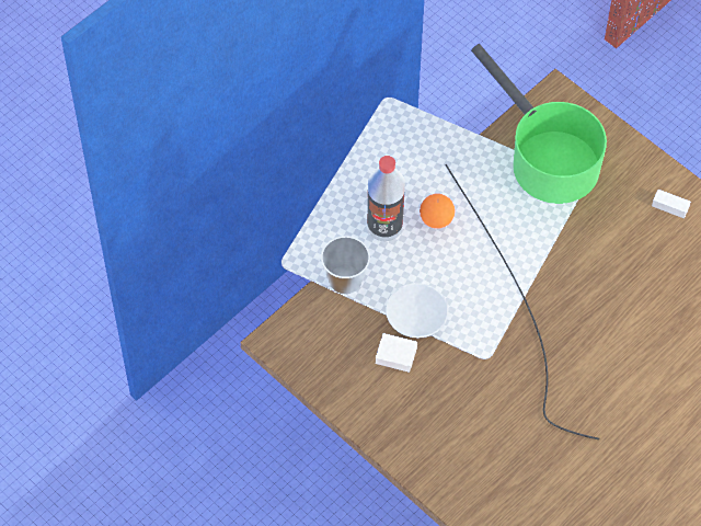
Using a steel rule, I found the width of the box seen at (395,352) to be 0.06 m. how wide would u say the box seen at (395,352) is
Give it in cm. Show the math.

Physical span ≈ 6.0 cm (your figure)
No estimate is needed, so the answer is 6.0 cm.
